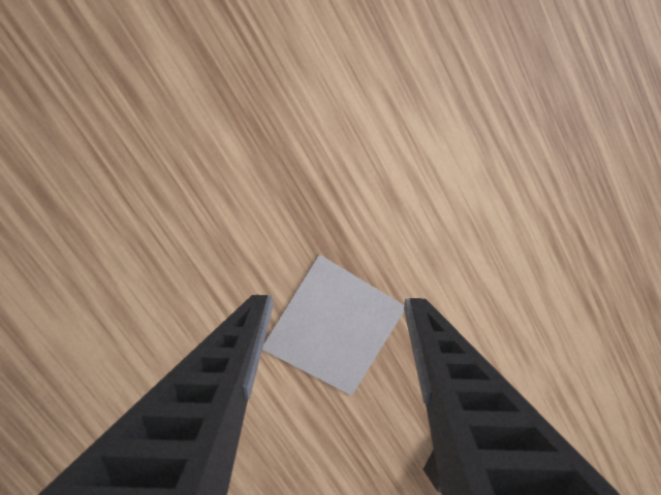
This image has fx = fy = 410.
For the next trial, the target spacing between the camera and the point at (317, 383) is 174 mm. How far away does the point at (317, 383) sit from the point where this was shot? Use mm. 252 mm.
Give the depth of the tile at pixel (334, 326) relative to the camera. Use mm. 247 mm.
